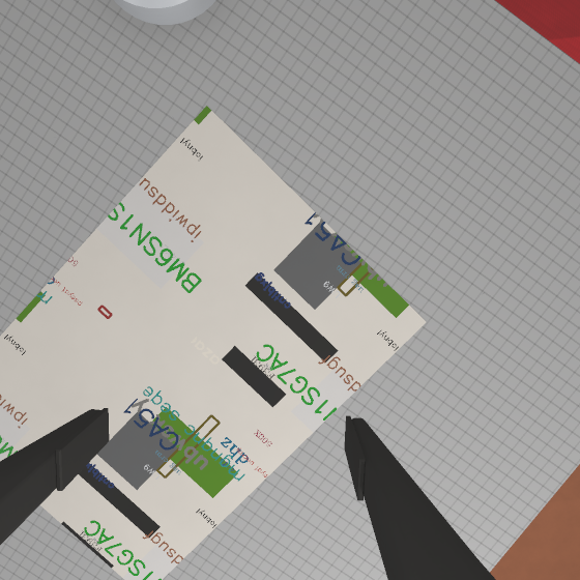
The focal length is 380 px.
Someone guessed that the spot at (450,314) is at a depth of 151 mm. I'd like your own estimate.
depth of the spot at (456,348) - 266 mm
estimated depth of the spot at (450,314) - 263 mm
